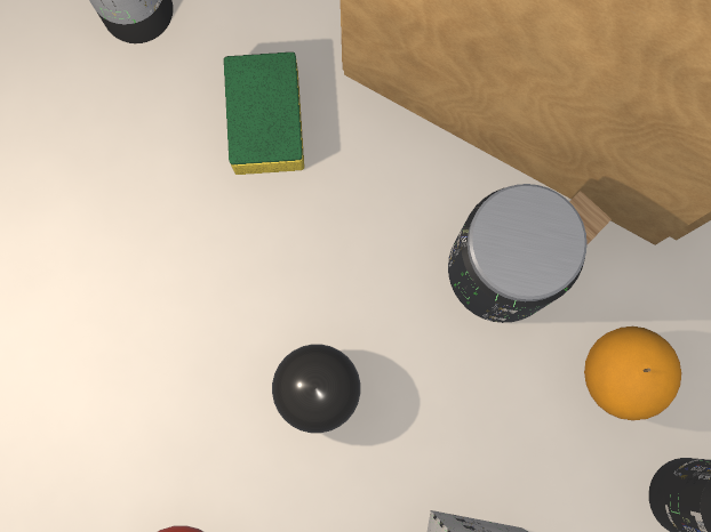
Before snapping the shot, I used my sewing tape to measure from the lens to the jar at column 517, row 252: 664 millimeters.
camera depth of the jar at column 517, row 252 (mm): 664
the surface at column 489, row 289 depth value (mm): 676
